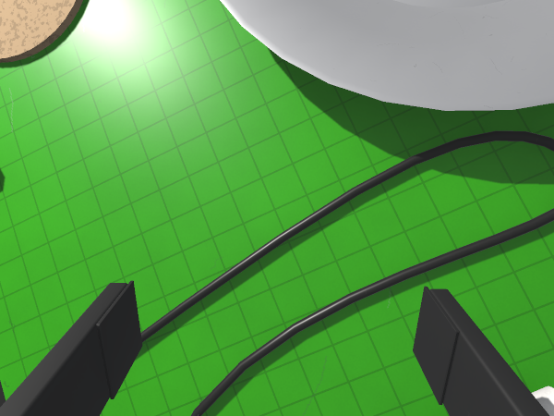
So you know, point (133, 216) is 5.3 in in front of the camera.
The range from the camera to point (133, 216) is 5.3 in.
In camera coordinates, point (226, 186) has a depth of 5.1 in.
